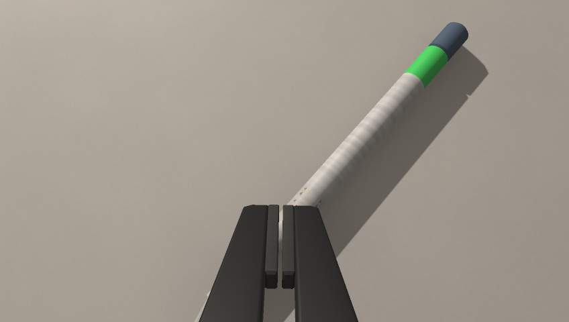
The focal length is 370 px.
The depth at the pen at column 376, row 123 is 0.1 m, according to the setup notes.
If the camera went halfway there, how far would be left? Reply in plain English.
That comes to 0.05 m.
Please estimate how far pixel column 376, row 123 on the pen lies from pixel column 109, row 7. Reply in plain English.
It comes to 0.092 m.
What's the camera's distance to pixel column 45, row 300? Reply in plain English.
That's 0.096 m.
